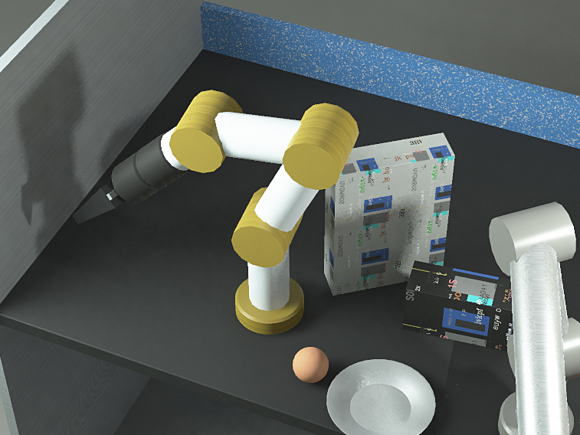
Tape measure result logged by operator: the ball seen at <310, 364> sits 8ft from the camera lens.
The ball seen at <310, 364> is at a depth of 8ft.
